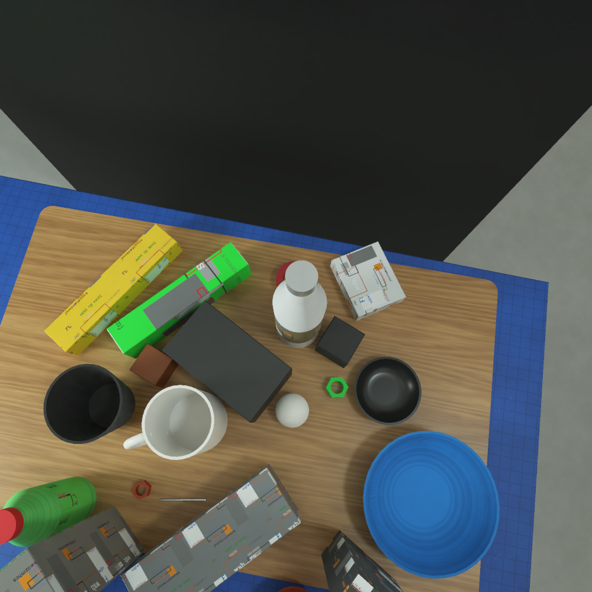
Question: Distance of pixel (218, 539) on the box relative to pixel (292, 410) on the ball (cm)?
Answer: 16.2

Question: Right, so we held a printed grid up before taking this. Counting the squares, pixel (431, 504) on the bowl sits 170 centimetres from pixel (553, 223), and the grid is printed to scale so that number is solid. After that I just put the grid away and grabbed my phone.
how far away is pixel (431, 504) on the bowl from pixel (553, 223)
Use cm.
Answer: 170

